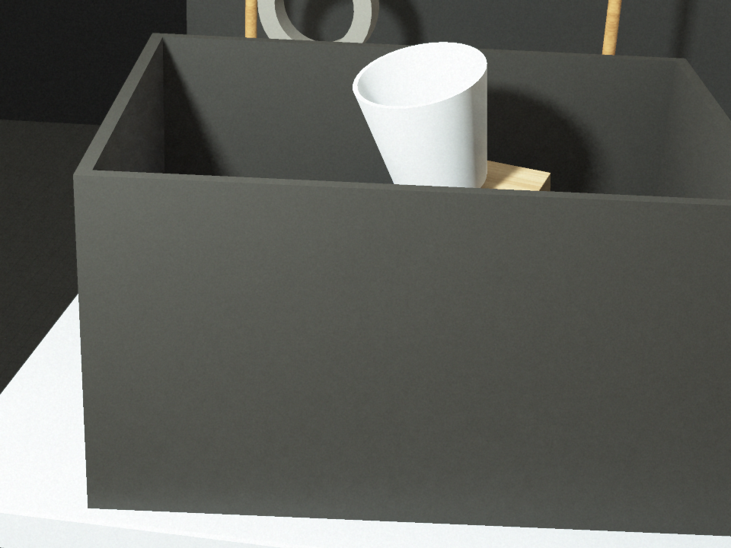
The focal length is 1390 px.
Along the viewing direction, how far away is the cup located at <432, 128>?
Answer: About 89.2 cm from the camera.
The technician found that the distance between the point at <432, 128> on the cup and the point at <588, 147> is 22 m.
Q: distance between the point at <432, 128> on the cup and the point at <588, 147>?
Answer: 22 m can't be right. It looks like about 21.7 cm.
